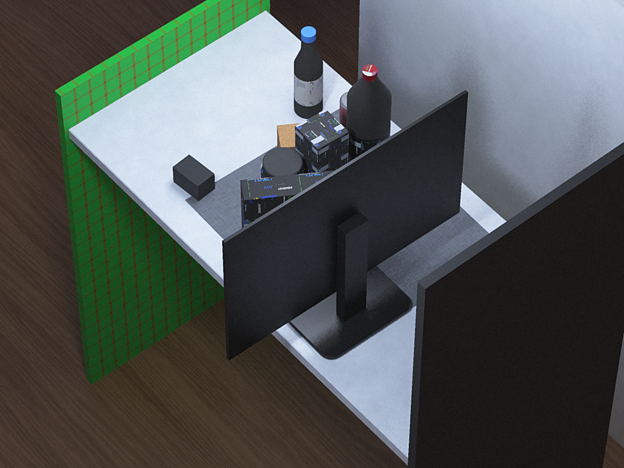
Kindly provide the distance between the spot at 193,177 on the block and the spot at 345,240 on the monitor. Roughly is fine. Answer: 0.5 m
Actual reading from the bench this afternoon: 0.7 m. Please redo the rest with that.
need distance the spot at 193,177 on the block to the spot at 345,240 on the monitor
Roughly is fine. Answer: 0.7 m
